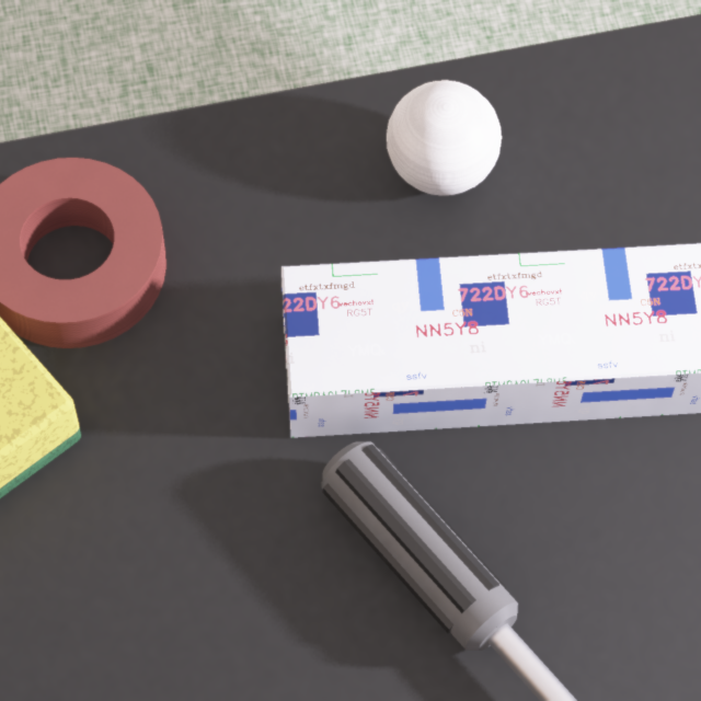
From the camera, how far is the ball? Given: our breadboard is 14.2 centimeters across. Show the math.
Actual size ≈ 3.9 cm
Opposite edges: (387, 138), (500, 138)
Apparent size = 500 − 387 = 113 px
Focal length ≈ 2180 px
Depth = focal length × actual size ÷ apparent size = 2180 × 3.9 ÷ 113 = 75.2 cm
